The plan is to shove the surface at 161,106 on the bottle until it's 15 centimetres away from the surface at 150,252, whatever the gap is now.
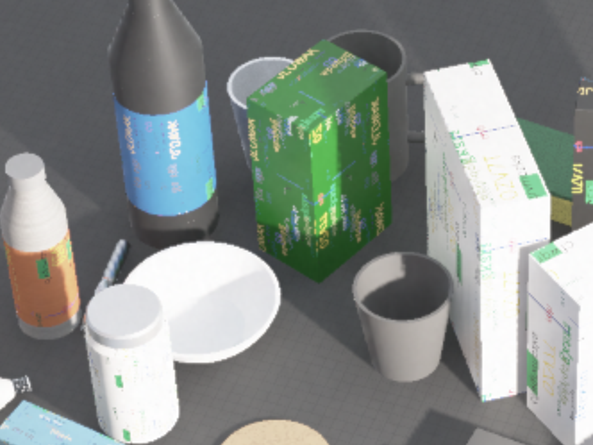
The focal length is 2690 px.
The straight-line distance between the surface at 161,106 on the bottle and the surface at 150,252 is 16 centimetres.
